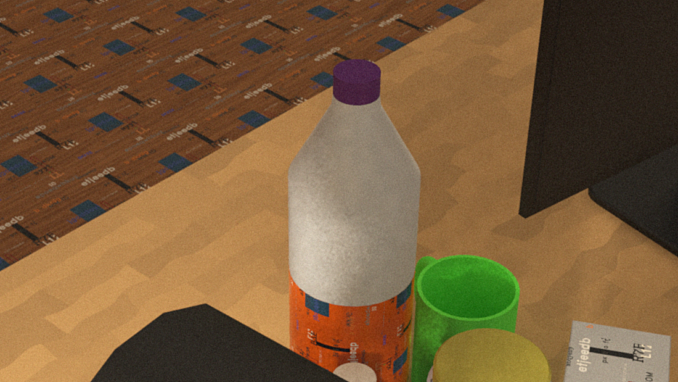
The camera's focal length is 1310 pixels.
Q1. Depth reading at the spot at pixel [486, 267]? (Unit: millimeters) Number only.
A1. 1014

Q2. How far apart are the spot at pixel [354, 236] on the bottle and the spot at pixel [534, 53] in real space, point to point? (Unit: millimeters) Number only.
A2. 683

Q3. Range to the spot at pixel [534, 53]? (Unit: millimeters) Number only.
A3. 1465

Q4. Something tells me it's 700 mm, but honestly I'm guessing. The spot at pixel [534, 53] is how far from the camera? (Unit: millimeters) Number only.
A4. 1465

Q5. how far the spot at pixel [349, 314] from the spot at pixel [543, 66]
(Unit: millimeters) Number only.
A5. 246

